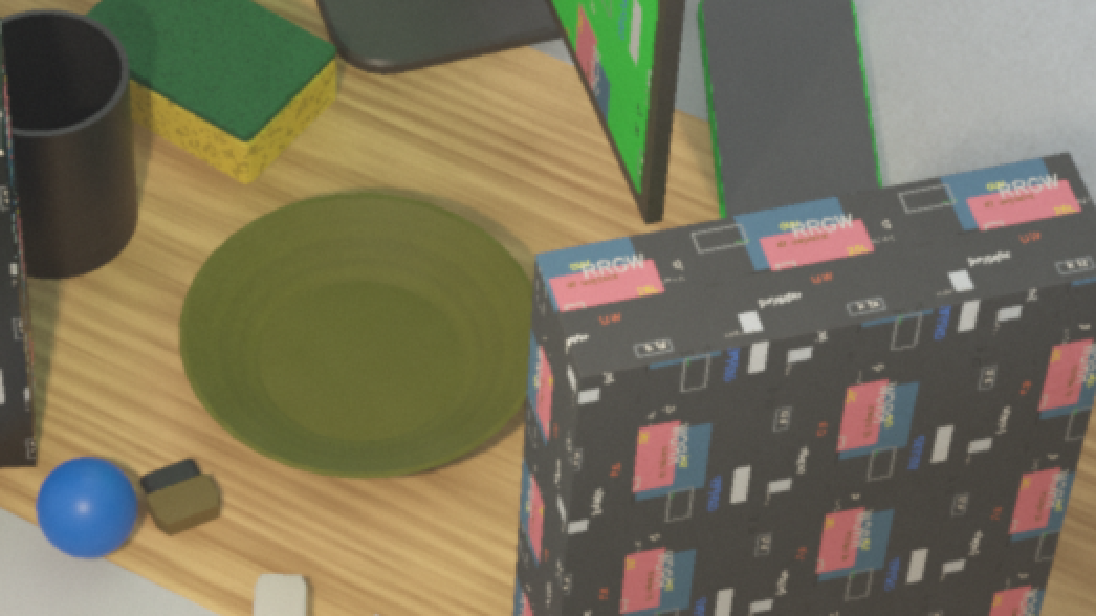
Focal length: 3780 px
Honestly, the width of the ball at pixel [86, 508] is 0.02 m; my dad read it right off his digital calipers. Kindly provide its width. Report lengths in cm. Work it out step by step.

Actual span = 2.0 cm (your figure)
Answer: 2.0 cm
